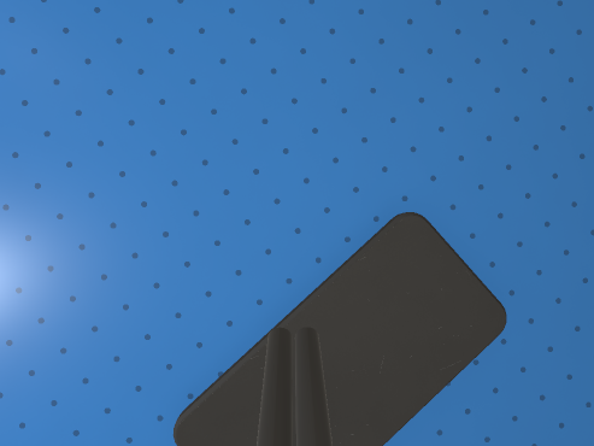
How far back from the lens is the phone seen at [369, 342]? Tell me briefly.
Maybe 15.5 cm.
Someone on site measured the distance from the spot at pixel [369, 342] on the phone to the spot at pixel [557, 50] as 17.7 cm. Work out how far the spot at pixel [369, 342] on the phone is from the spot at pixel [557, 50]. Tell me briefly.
The answer is 17.7 cm.
